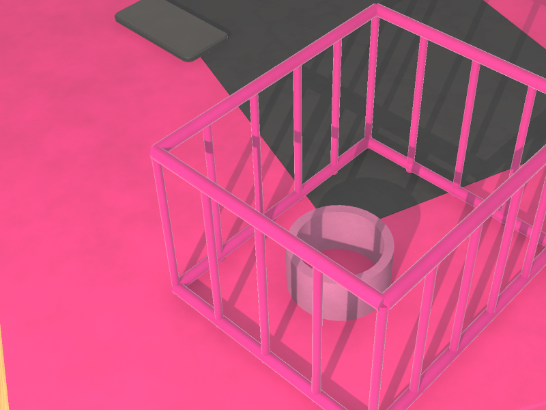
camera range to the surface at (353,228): 0.796m.
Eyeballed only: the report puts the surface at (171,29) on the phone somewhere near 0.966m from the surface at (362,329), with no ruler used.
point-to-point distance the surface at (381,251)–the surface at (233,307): 0.138m.
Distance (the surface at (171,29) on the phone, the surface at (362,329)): 0.494m.
